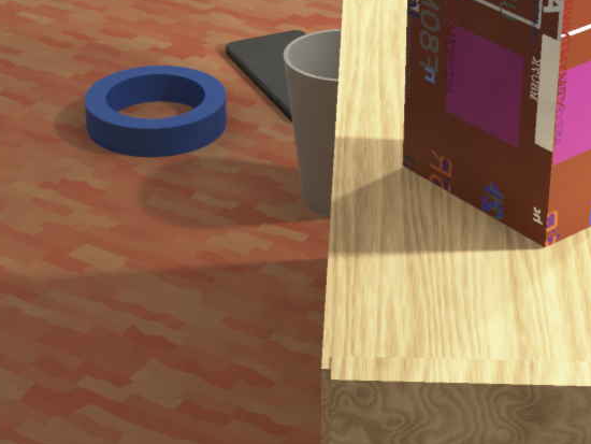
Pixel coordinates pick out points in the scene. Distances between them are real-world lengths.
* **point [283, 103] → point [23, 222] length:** 24 cm
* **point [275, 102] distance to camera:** 130 cm
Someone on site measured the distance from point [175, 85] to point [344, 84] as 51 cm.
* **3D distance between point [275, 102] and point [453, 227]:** 61 cm
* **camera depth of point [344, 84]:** 74 cm
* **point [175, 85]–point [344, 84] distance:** 51 cm
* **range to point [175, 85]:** 123 cm
